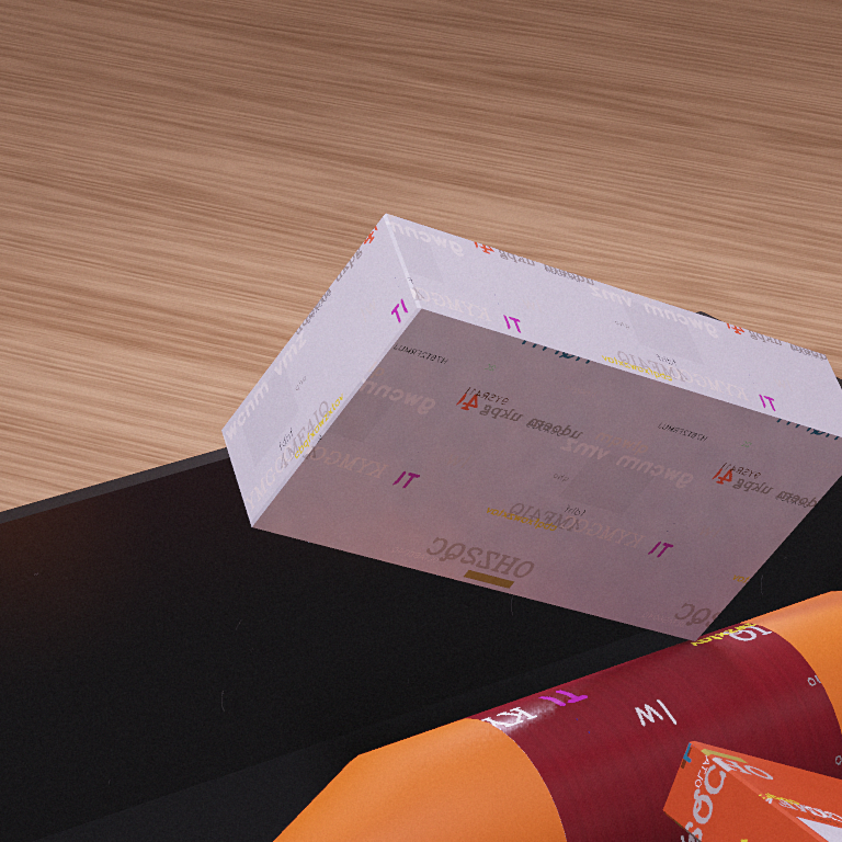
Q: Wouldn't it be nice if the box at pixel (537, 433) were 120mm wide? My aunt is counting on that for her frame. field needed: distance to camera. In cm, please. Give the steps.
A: Actual size ≈ 10.3 cm
Opposite edges: (495, 589), (594, 281)
Apparent size = √((594 - 495)² + (589 - 281)²) = 324 px
Focal length ≈ 3810 px
Distance from the camera = focal length · actual size / apparent size = 3810 · 10.3 / 324 = 121.1 cm
